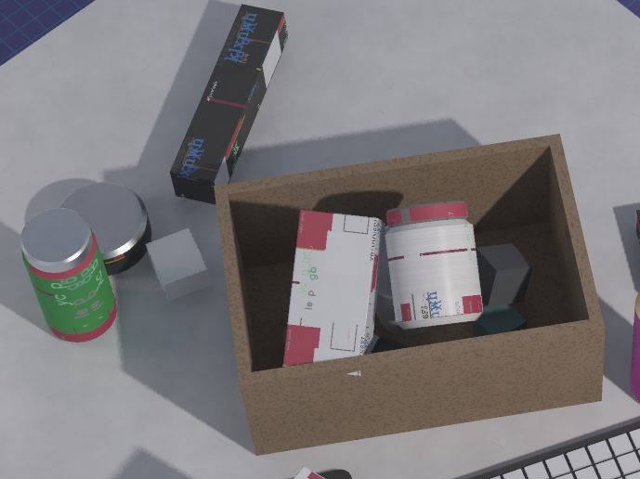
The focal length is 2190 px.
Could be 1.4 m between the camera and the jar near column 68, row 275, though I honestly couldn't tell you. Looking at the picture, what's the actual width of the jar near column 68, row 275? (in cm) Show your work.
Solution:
Distance from the camera ≈ 185.8 cm
Edges: (34, 286), (103, 263)
Span in the image = sqrt((103 - 34)^2 + (286 - 263)^2) = 73 px
True span = distance from the camera * span in the image / focal length = 185.8 * 73 / 2190 = 6.2 cm
